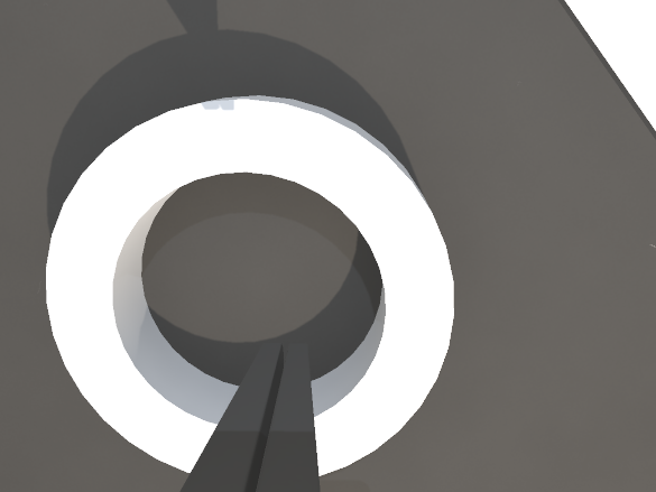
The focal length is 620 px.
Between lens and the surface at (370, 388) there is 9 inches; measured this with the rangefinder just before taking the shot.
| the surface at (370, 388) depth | 9 inches |
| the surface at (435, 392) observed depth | 10.3 inches |
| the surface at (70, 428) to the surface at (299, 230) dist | 5.4 inches |
